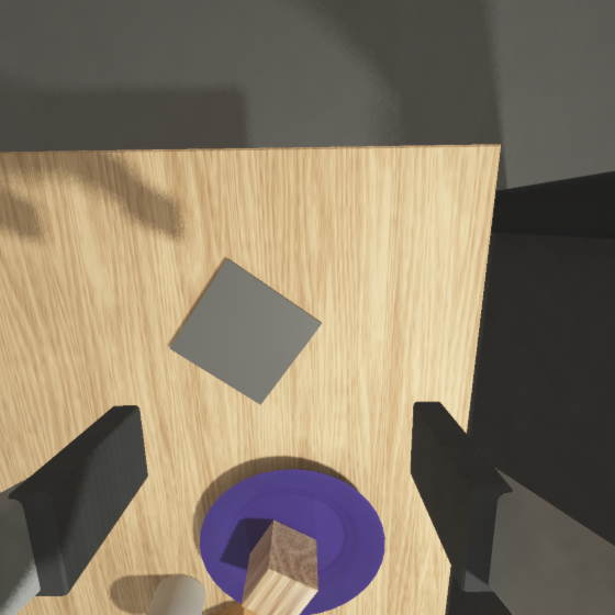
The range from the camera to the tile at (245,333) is 10.8 inches.
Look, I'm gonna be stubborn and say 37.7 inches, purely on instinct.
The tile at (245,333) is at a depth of 10.8 inches.
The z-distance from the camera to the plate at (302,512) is 12.6 inches.
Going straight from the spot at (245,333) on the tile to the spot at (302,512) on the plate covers 7.4 inches.
